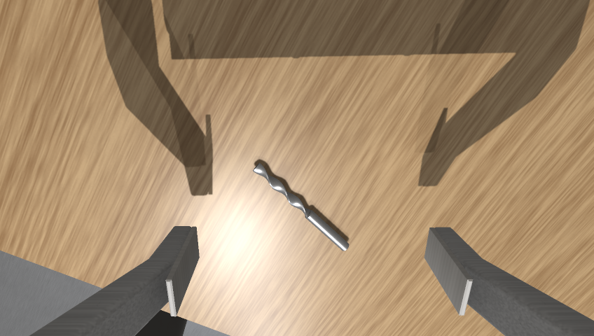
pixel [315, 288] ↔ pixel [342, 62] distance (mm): 102
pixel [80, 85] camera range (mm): 124
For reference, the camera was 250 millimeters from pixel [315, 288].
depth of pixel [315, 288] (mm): 250
